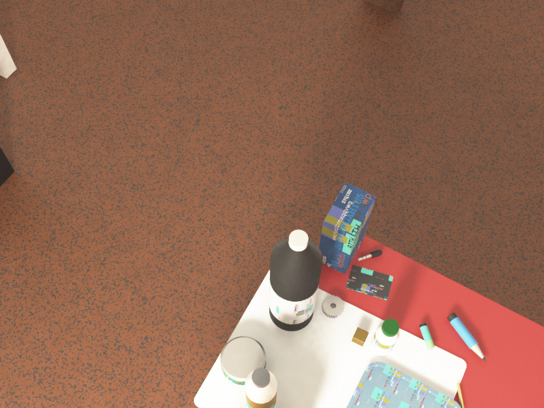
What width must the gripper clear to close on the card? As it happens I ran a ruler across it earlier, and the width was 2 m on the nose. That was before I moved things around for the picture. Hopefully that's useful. Roughly 2 inches. The 2 m figure must have the wrong number or unit.
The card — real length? 3.3 inches
